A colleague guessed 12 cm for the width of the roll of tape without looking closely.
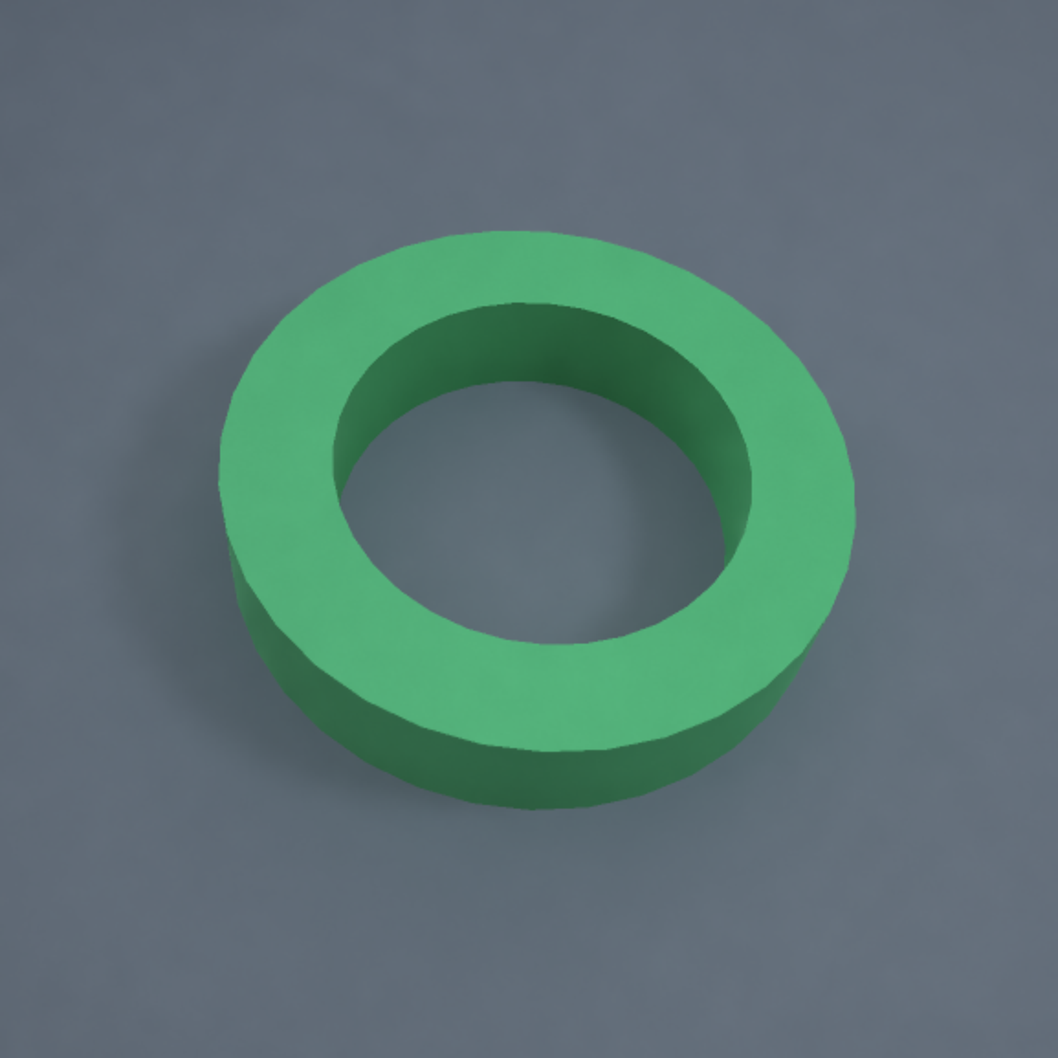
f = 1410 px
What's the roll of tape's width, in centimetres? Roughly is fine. 11
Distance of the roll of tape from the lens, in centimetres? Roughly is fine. 23
